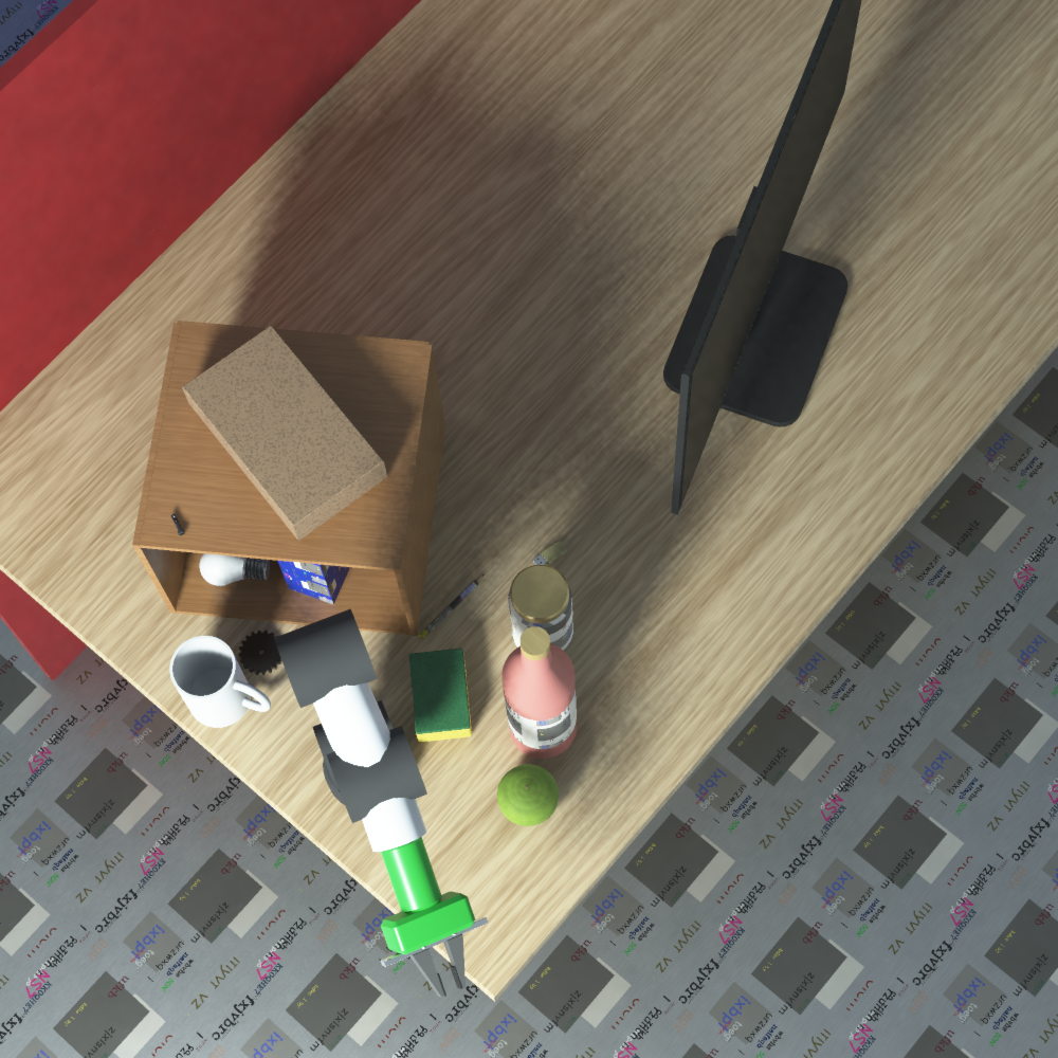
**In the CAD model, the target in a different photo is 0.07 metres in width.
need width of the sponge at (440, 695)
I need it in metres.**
Close to 0.06 metres.

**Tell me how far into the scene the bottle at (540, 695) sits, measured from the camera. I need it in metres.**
Its depth is about 2.25 metres.

